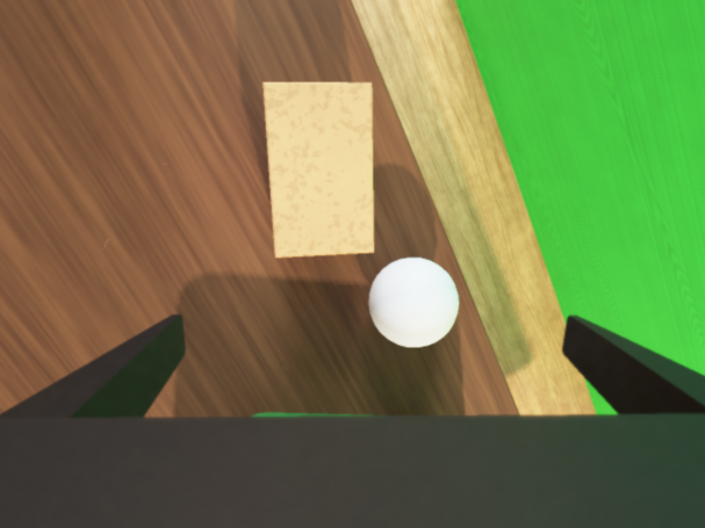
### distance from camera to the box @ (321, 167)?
0.213 metres.

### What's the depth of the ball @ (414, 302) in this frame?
0.244 metres.

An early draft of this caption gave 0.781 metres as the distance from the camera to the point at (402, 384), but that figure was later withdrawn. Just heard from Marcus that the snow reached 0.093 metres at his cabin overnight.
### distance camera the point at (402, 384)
0.318 metres.

